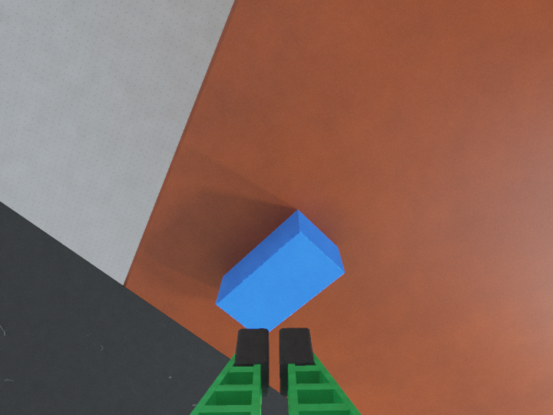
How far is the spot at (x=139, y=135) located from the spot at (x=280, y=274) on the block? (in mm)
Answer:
1067
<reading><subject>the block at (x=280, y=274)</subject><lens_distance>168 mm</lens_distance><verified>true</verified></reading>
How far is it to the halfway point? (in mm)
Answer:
84
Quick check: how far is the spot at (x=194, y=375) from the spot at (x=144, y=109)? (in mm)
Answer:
1005
